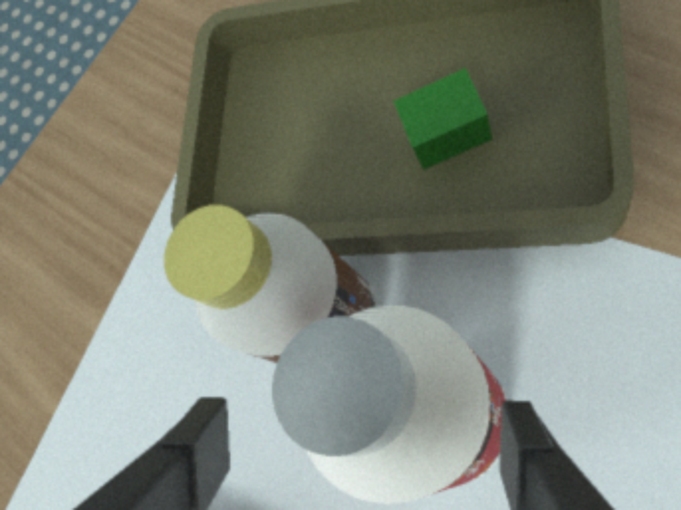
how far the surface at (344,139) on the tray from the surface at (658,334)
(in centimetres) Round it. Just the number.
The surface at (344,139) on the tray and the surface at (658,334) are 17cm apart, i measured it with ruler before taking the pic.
17
